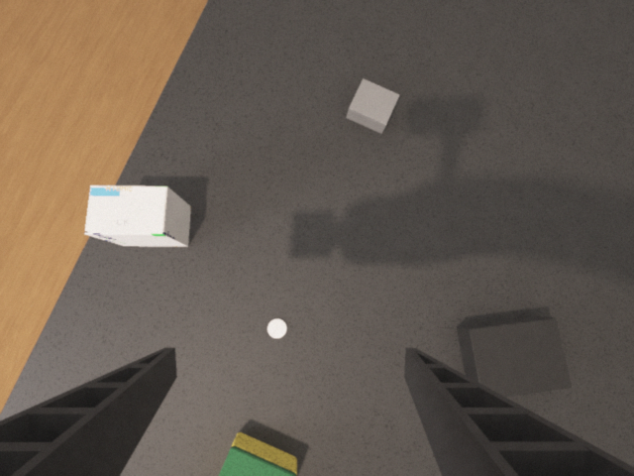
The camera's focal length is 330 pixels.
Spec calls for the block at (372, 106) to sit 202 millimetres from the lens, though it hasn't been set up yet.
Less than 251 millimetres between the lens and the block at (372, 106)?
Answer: Nope.
